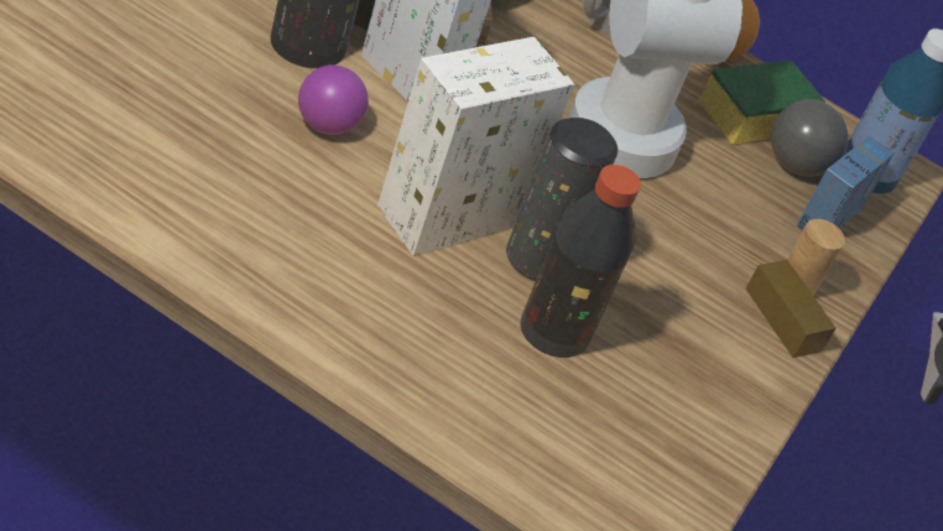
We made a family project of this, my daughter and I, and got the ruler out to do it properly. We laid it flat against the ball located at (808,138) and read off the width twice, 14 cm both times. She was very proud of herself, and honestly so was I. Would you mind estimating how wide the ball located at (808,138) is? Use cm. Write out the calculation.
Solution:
Actual size = 14.0 cm (from the question)
There's nothing to calculate: the width is 14.0 cm.
